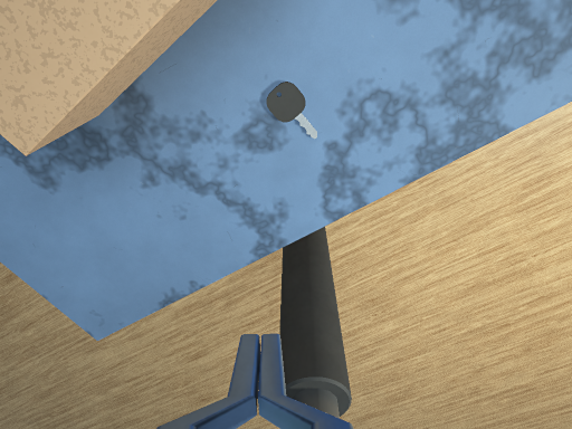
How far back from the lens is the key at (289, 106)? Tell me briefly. The scene depth at the key at (289, 106) is 28.5 cm.
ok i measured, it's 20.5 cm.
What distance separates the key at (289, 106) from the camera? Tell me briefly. The key at (289, 106) is at a depth of 20.5 cm.
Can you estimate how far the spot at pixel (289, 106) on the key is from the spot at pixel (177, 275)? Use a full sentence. As the crow flies, the spot at pixel (289, 106) on the key to the spot at pixel (177, 275) is 14.7 cm.
